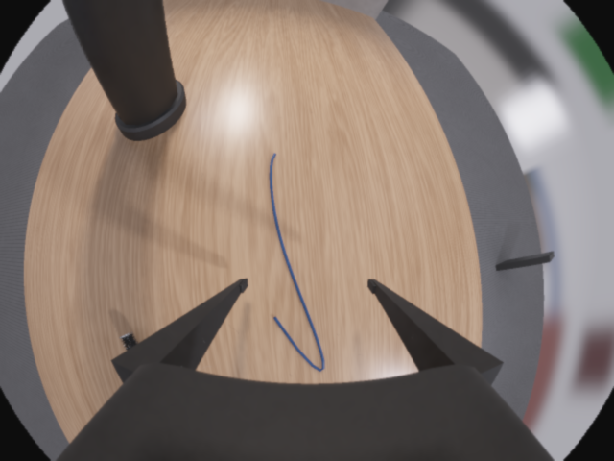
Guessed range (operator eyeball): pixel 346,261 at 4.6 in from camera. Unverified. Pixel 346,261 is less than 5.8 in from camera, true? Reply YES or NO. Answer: NO
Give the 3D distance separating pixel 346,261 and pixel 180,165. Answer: 7.5 in
